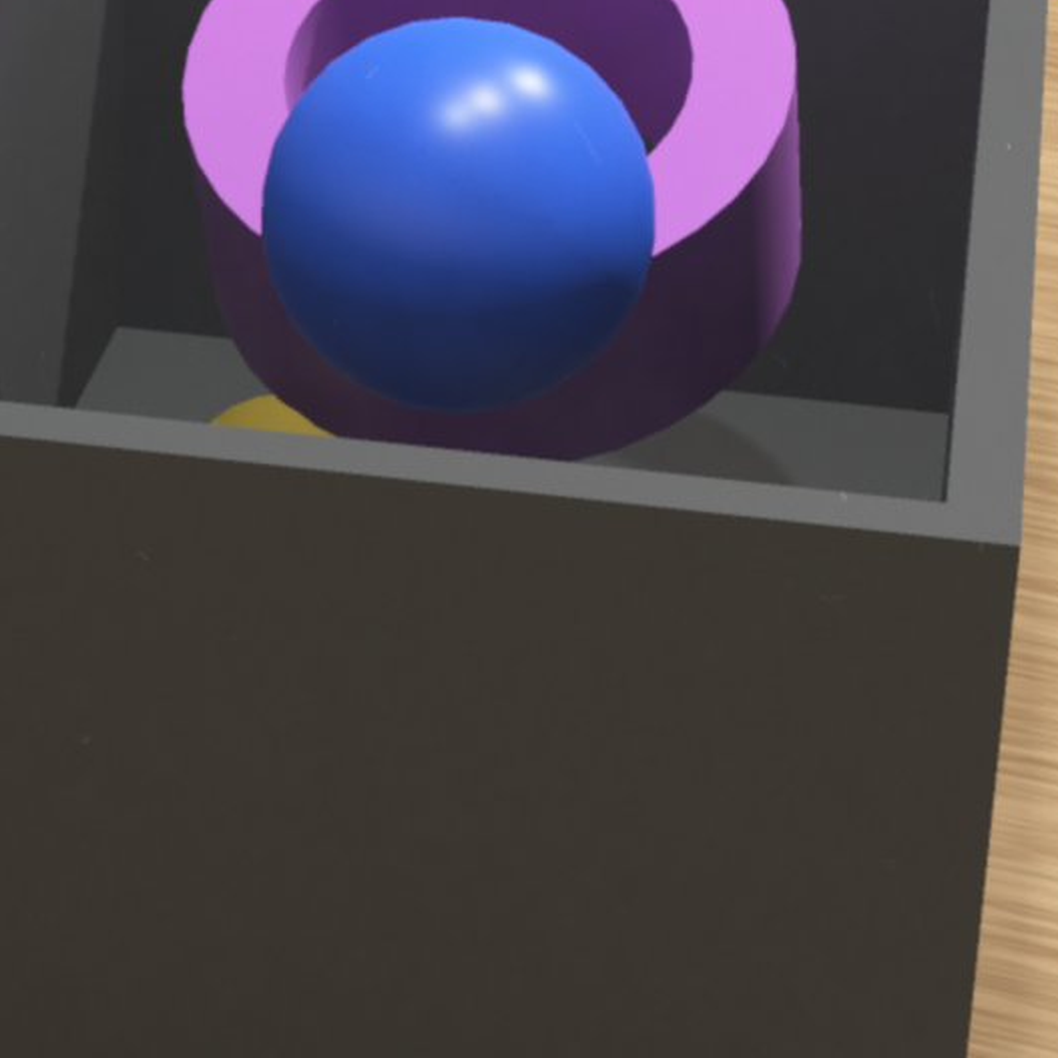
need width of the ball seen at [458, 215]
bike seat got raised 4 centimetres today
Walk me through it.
Distance ≈ 72.0 cm
Endpoints: (261, 215), (653, 215)
Apparent size = 653 - 261 = 392 px
Focal length ≈ 4340 px
Actual size = distance · apparent size / focal length = 72.0 · 392 / 4340 = 6.5 cm
